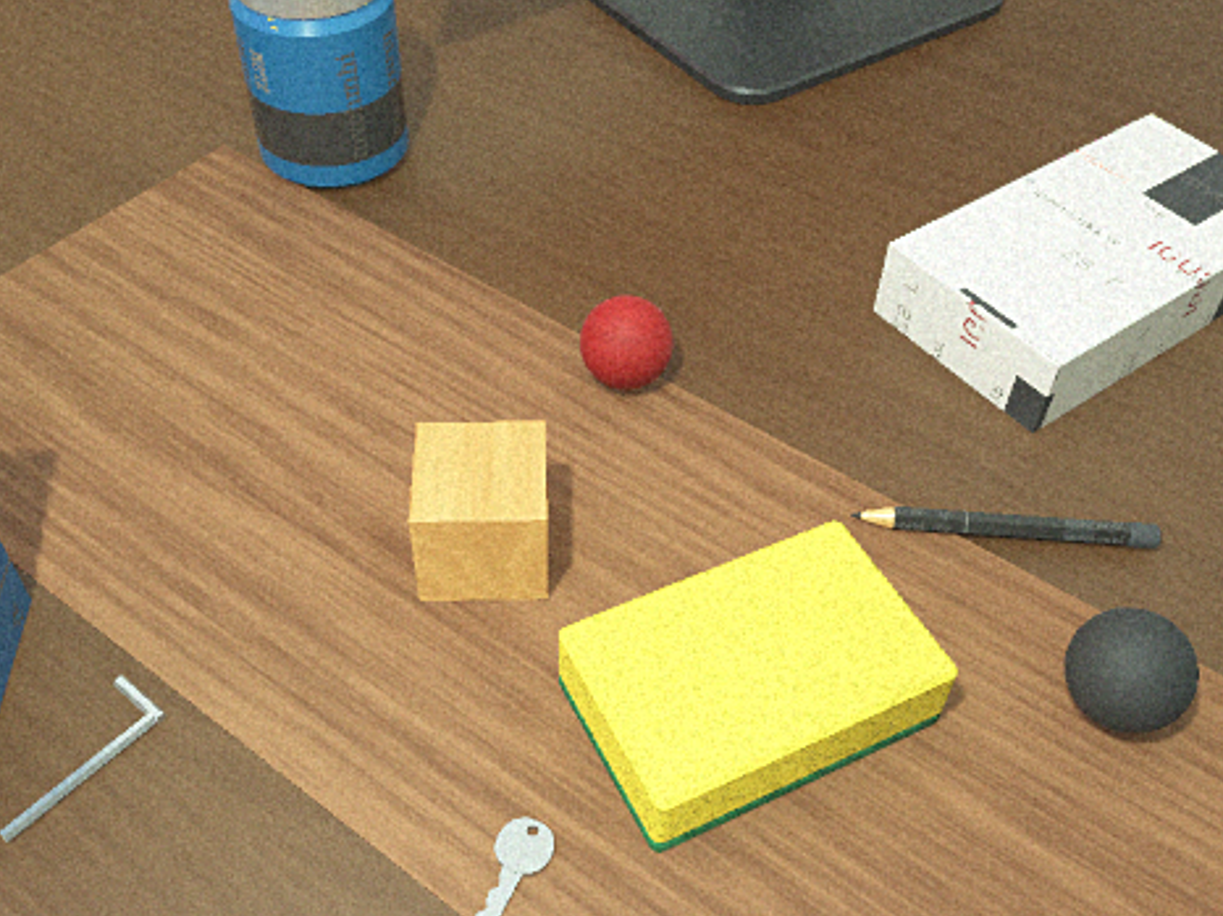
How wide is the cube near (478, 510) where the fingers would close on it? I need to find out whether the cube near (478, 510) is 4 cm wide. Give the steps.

Depth ≈ 44.3 cm
Opposite edges: (410, 511), (544, 511)
Apparent size = 544 - 410 = 134 px
Focal length ≈ 1280 px
True size = depth * apparent size / focal length = 44.3 * 134 / 1280 = 4.6 cm
